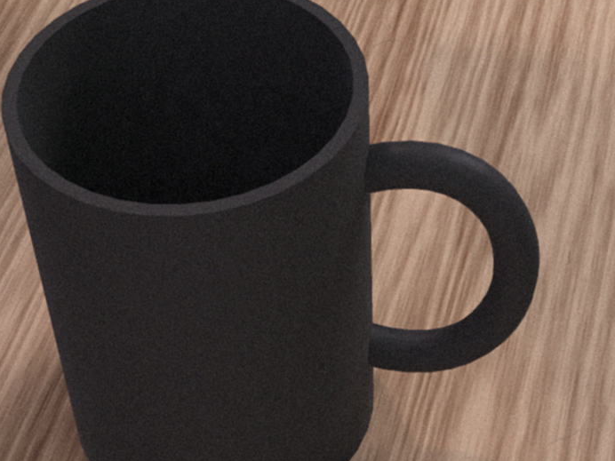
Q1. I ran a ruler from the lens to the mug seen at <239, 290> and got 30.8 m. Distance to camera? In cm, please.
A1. 30.8 m can't be right. It looks like about 30.8 centimetres.

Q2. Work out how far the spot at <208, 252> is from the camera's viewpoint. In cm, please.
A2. About 29.8 centimetres.

